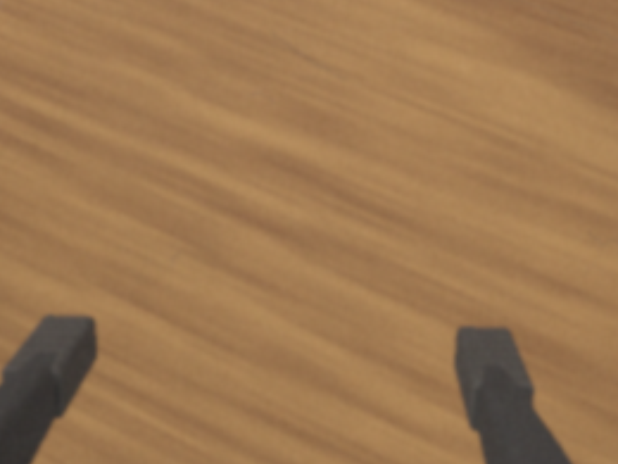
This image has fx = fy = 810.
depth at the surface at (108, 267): 247 mm
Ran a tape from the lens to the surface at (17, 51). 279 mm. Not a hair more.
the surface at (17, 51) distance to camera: 279 mm
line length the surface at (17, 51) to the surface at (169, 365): 120 mm
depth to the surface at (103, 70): 272 mm
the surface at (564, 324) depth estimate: 239 mm
